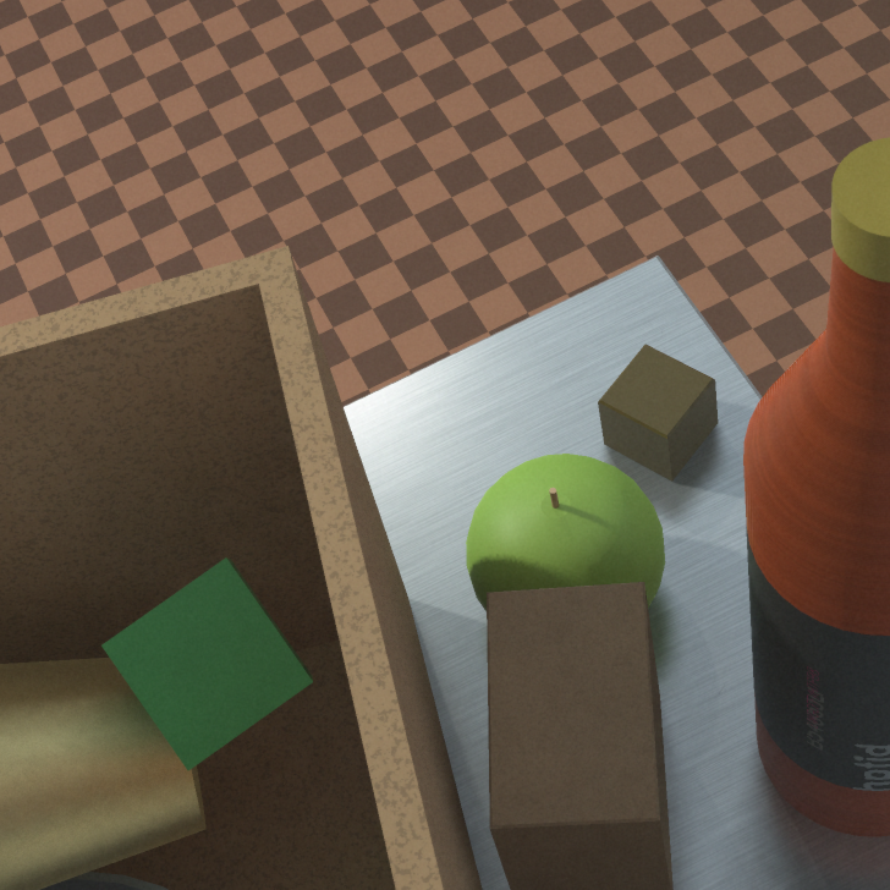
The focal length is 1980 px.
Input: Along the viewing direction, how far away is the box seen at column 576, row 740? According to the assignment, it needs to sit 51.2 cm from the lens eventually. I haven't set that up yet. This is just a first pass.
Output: 62.3 cm
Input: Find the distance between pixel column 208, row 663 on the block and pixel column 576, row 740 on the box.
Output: 12.1 cm
